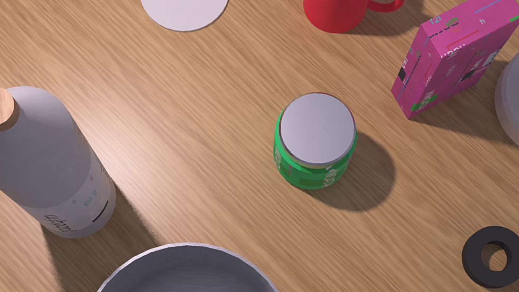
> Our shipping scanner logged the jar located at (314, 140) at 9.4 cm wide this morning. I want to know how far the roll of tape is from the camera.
It's 107.2 cm away.
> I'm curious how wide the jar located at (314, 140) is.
9.4 cm wide.
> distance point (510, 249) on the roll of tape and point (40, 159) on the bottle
Straight line: 57.9 cm.
